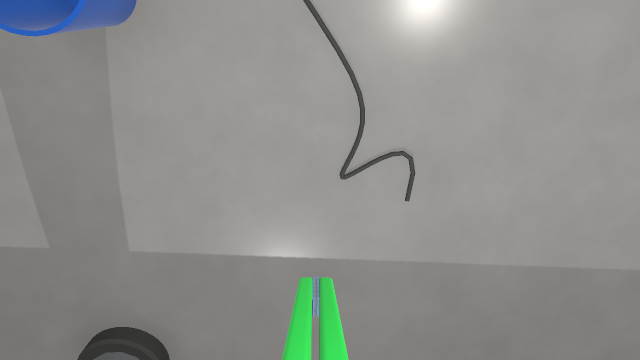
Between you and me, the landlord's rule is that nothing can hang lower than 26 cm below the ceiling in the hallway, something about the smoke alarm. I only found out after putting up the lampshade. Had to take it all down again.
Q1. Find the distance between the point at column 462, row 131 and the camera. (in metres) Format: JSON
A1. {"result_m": 0.32}

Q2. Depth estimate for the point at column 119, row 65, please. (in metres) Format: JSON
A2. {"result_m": 0.288}

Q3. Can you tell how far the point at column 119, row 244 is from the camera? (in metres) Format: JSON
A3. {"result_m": 0.341}

